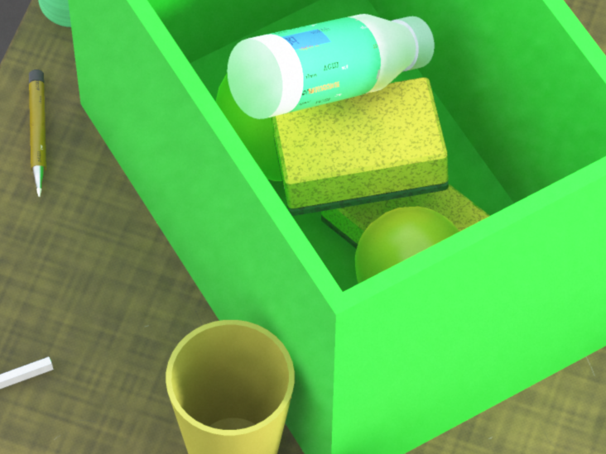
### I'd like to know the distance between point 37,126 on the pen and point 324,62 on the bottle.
~0.24 metres

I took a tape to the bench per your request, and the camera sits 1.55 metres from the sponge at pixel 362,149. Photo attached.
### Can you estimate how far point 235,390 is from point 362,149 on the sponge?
~0.15 metres

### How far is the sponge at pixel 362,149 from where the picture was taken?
1.55 metres

